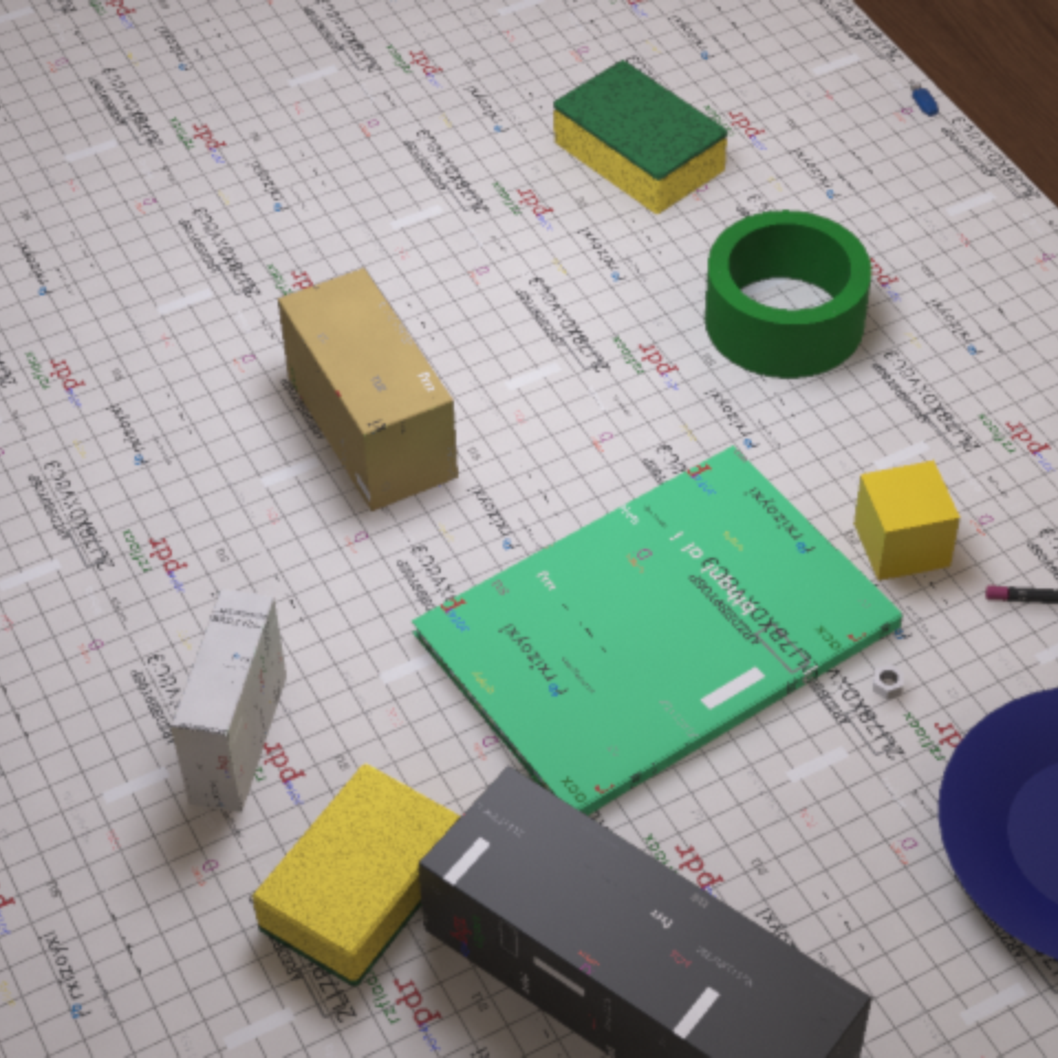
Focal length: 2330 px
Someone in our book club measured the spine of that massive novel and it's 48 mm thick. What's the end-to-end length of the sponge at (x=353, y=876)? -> The span of the sponge at (x=353, y=876) along its longest direction is 102 mm.
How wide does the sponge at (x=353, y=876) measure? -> The sponge at (x=353, y=876) measures 70 mm across.
